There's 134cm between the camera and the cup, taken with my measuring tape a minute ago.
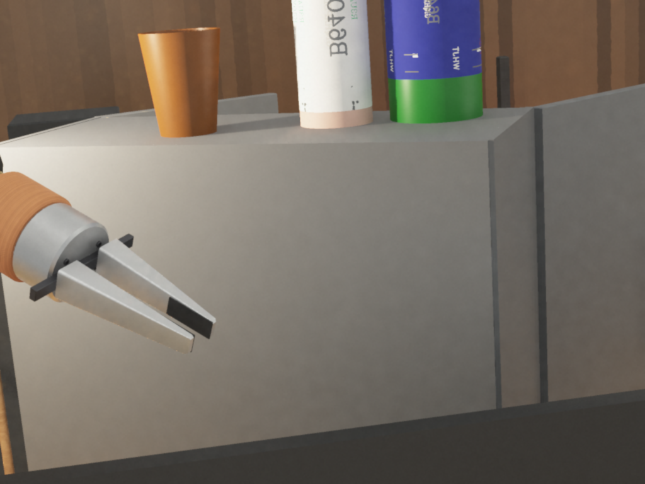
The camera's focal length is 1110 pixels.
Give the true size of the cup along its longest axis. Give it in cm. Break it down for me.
Depth = 134.0 cm (from the question)
Edge pixels: (179, 29), (186, 136)
Size in the image = √((186 - 179)² + (136 - 29)²) = 107 px
Actual size = depth × size in the image / focal length = 134.0 × 107 / 1110 = 12.9 cm
